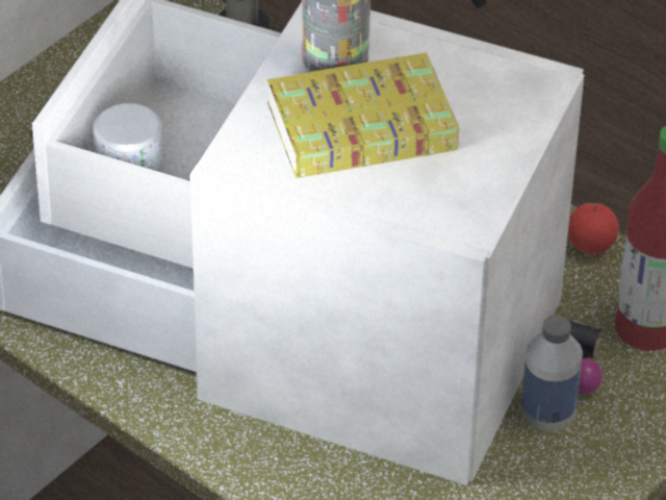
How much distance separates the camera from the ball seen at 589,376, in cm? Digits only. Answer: 315
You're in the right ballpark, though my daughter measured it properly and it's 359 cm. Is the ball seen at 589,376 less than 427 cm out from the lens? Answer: yes
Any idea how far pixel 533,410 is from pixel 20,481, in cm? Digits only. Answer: 130
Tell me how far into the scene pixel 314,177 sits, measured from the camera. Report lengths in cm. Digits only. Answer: 332
